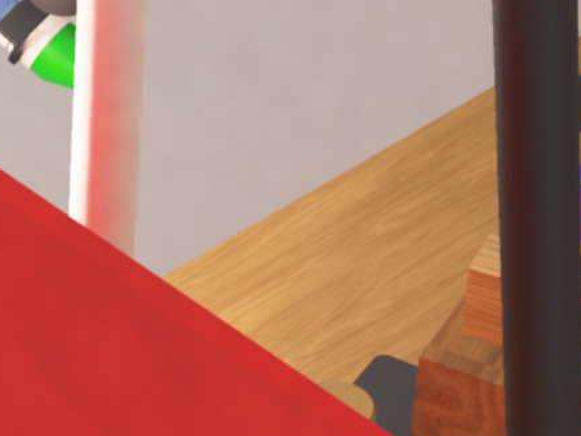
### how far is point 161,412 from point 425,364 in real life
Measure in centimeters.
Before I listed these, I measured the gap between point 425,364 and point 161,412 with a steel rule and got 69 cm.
69 cm

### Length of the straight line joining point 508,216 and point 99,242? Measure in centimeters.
40 cm

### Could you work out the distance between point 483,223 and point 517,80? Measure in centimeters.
115 cm

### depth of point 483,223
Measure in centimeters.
485 cm

